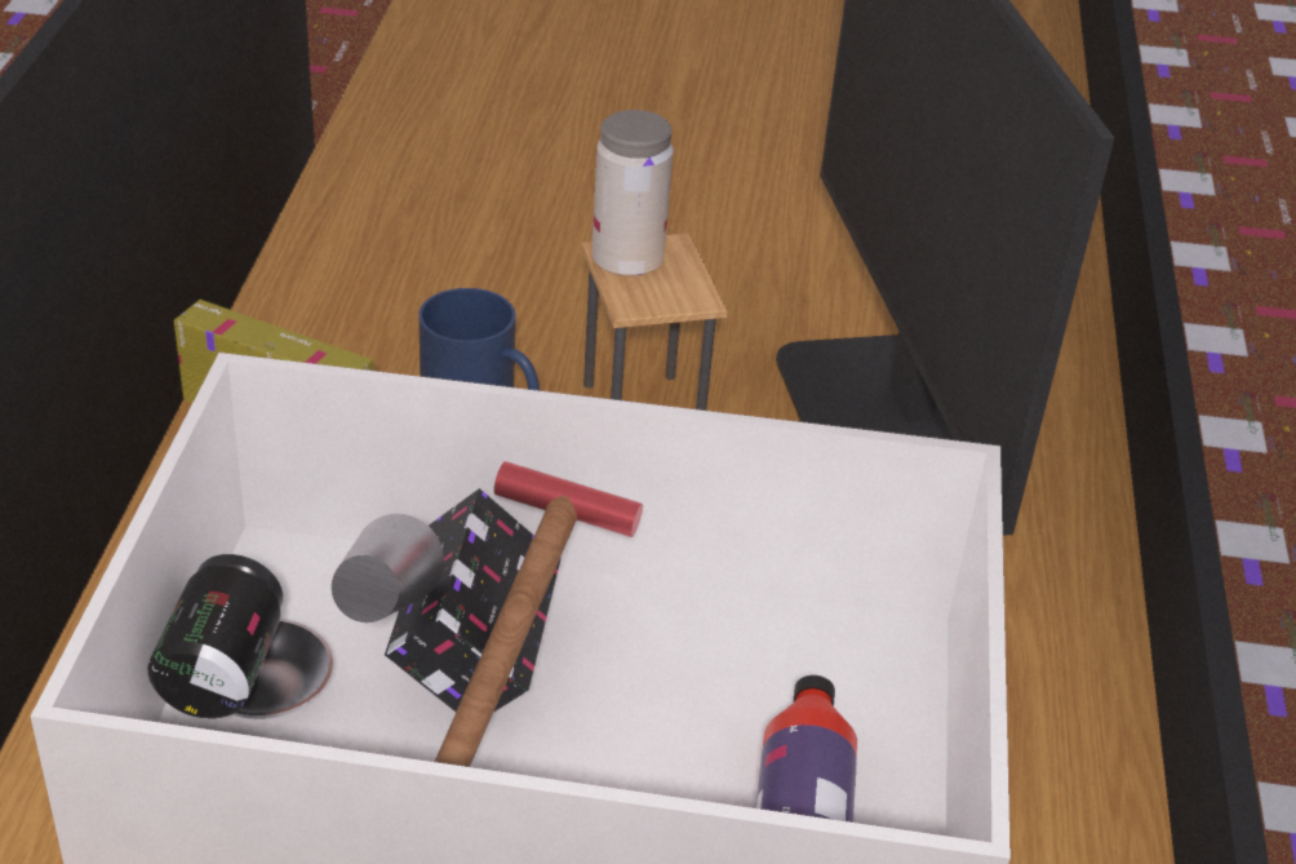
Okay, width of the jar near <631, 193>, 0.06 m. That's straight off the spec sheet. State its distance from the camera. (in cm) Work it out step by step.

True span = 6.0 cm, as given
Endpoints: (596, 191), (669, 195)
Span in the image = √((669 − 596)² + (195 − 191)²) = 73 px
Focal length ≈ 1870 px
Depth = focal length × true span ÷ span in the image = 1870 × 6.0 ÷ 73 = 153.7 cm
